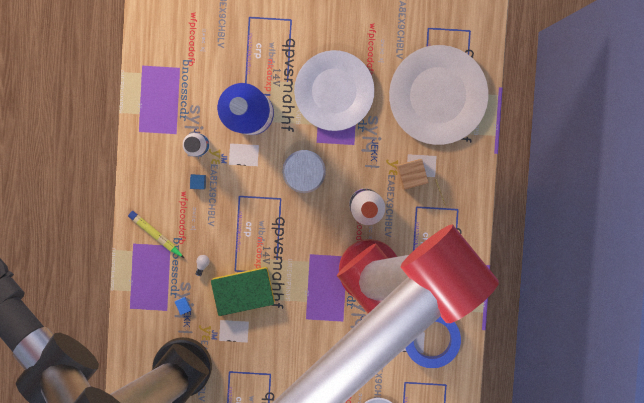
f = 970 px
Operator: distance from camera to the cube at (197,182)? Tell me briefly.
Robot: Looks like 192 cm.
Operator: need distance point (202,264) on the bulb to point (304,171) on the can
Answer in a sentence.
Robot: It's about 28 cm.
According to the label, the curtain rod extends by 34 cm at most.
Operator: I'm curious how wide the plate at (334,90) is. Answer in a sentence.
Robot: I'd estimate 16 cm.
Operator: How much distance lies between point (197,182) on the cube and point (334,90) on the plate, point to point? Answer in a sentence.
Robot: I get 33 cm.
